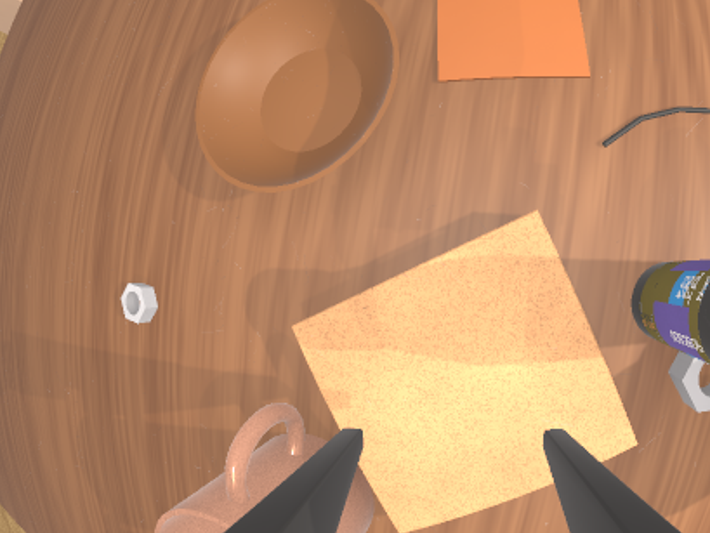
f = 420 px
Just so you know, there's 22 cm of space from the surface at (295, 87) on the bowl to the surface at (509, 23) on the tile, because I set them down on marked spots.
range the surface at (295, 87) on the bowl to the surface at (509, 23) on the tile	22 cm.
